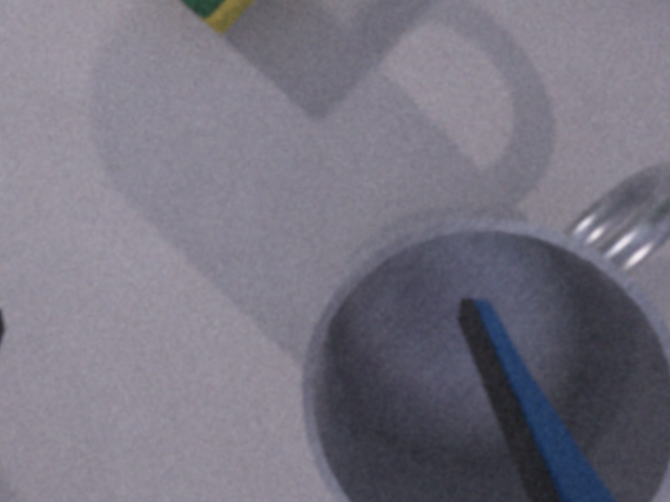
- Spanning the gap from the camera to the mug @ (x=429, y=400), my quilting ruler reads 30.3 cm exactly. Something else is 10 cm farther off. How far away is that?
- 40.3 cm.
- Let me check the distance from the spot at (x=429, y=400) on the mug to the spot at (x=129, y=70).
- 16 cm.
